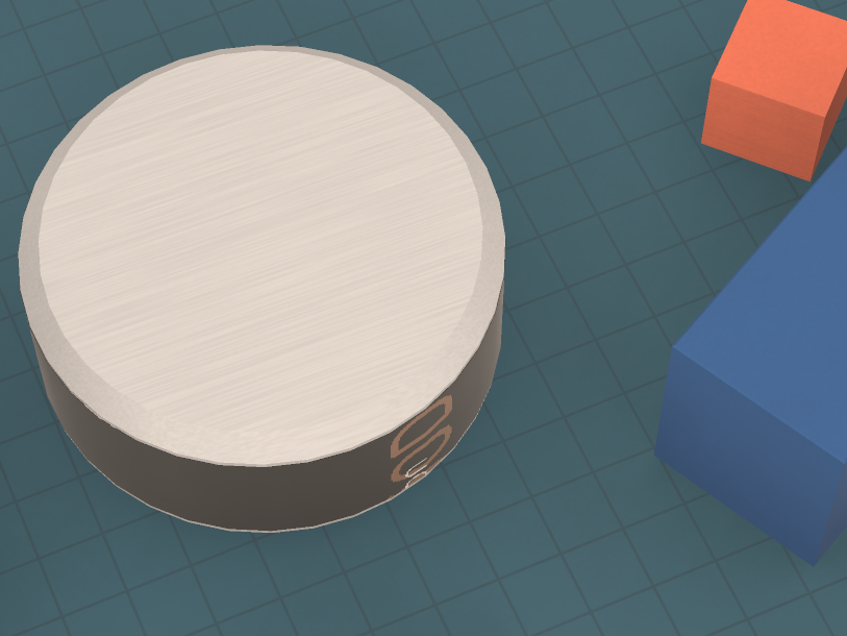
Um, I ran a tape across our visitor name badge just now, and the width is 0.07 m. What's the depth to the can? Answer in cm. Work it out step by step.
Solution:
True size ≈ 8.3 cm
Edges: (20, 278), (502, 298)
Size in pixels = √((502 - 20)² + (298 - 278)²) = 482 px
Focal length ≈ 2720 px
Depth = focal length · true size / size in pixels = 2720 · 8.3 / 482 = 46.8 cm
